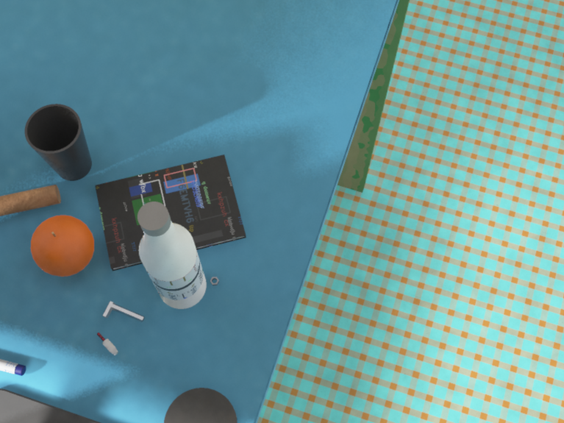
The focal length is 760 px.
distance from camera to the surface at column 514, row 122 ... 79.2 inches
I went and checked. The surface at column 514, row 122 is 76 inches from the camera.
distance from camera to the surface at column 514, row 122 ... 76 inches
